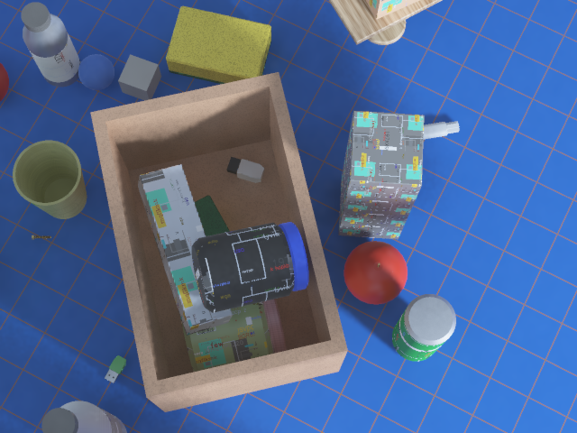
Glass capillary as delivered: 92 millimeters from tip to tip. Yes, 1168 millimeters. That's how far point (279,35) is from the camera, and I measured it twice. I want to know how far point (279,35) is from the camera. 1168 millimeters
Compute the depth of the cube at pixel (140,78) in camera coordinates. 1119 millimeters
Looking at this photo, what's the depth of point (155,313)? 1061 millimeters
